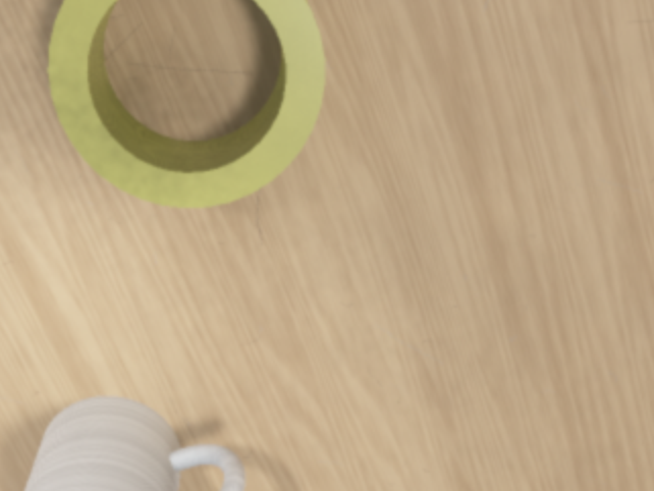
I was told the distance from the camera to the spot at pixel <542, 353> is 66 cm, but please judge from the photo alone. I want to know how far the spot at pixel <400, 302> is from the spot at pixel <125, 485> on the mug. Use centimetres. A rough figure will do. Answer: 16 cm.
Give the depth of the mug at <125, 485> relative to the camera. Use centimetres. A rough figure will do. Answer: 40 cm.
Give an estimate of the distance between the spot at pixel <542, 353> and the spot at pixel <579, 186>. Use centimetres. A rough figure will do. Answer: 9 cm.
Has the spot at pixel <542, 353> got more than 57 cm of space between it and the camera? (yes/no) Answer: No.
